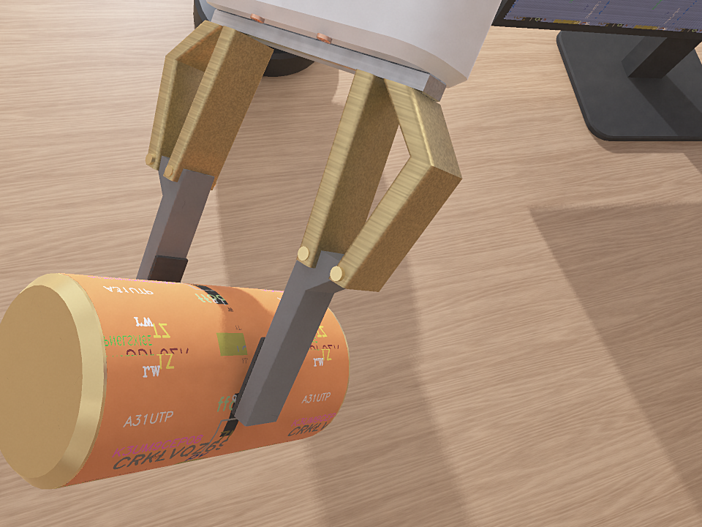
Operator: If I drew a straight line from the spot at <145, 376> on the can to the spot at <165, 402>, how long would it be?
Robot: 1.1 cm.
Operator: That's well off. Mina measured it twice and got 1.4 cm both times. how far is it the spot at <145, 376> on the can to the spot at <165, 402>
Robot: 1.4 cm.
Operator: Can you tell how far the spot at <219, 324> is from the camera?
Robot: 26.3 cm.
